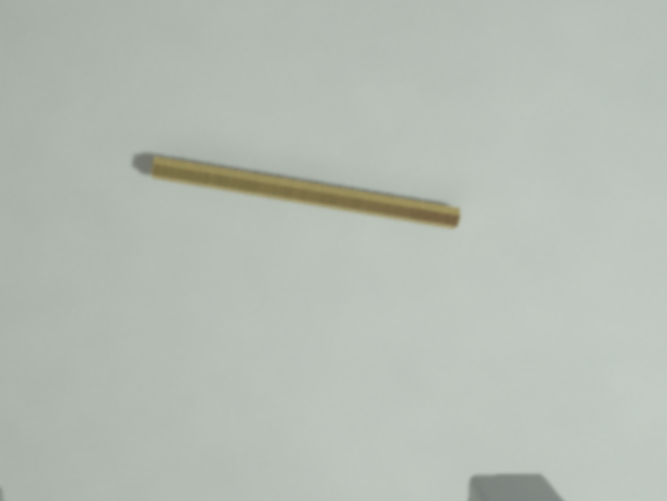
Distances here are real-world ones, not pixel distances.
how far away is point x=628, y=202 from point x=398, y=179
54 mm.
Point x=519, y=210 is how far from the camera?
213 mm.
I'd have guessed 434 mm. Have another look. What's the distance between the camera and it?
213 mm.
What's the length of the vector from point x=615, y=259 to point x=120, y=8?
128 mm.
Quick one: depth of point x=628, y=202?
215 mm.
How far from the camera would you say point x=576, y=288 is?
220 mm.
